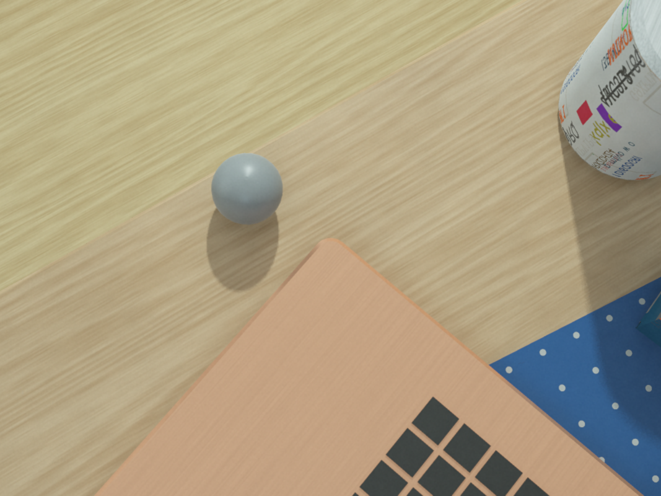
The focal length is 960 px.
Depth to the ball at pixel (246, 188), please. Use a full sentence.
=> The distance between the lens and the ball at pixel (246, 188) is 44.8 centimetres.
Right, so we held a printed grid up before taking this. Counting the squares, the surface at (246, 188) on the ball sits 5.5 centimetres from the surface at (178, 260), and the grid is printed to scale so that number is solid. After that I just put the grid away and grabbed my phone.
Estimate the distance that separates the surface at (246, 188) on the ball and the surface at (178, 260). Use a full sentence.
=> Going straight from the surface at (246, 188) on the ball to the surface at (178, 260) covers 5.5 centimetres.
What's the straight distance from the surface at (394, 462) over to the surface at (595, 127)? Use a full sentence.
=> In the real scene, the surface at (394, 462) and the surface at (595, 127) are separated by 18.6 centimetres, point to point.
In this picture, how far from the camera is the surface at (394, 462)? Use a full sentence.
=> The surface at (394, 462) sits 44.4 centimetres from the camera.
